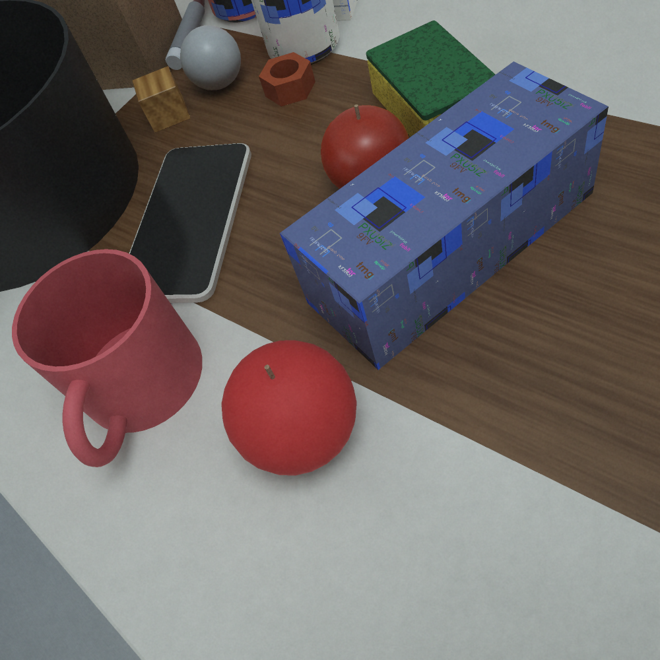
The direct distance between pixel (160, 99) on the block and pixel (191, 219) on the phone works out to 13 cm.
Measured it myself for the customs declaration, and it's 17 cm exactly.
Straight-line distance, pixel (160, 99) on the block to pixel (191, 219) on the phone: 17 cm.
